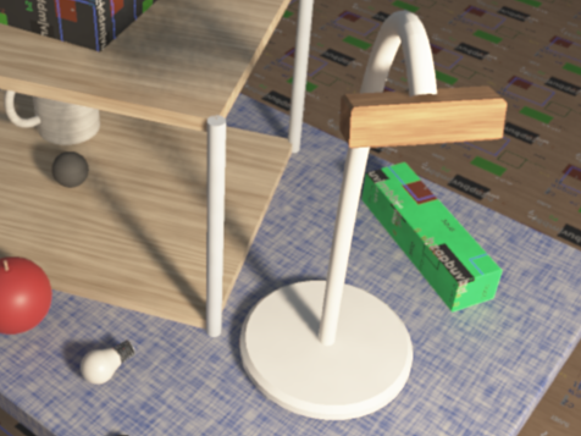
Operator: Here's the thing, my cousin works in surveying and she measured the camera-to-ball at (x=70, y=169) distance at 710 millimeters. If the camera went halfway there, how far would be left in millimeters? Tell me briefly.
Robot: It works out to 355 mm.
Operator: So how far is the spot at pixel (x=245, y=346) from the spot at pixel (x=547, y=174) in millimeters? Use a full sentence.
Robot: Measured point to point, the spot at pixel (x=245, y=346) and the spot at pixel (x=547, y=174) are 1230 mm apart.
